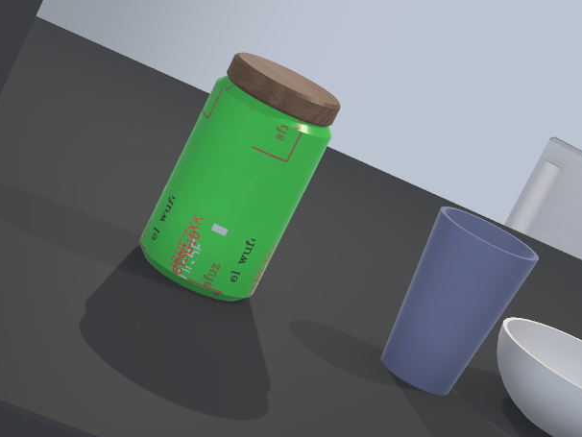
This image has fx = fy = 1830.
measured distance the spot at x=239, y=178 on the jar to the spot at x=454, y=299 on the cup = 152 millimeters
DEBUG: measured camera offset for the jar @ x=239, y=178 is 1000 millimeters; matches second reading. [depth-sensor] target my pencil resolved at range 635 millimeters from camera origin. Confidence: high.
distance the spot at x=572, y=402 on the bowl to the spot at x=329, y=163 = 530 millimeters
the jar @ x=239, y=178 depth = 1000 millimeters
